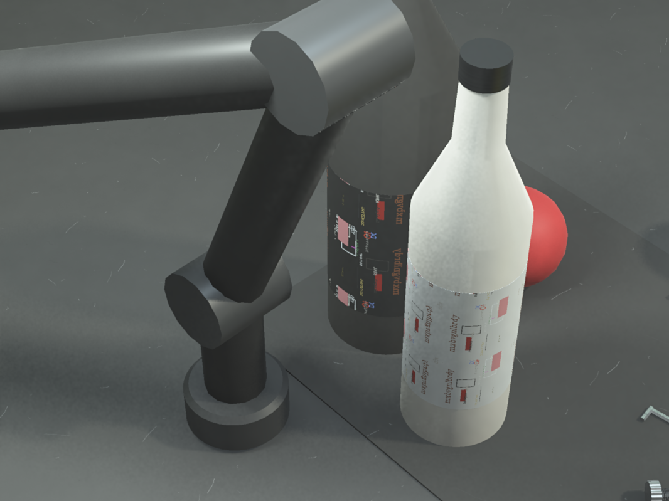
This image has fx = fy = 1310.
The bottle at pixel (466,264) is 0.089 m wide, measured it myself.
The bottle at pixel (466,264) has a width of 0.089 m.
